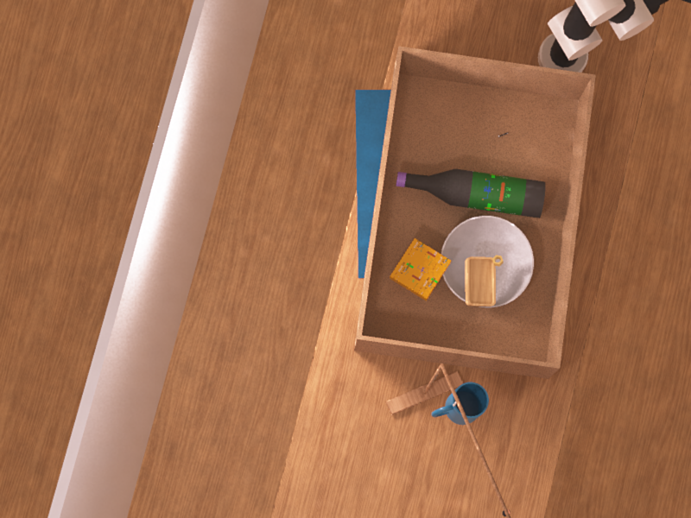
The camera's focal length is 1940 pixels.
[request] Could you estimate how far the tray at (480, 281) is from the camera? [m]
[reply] roughly 3.92 meters
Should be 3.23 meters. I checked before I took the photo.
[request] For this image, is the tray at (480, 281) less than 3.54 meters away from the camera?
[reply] yes
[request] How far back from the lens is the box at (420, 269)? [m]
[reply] roughly 3.22 meters
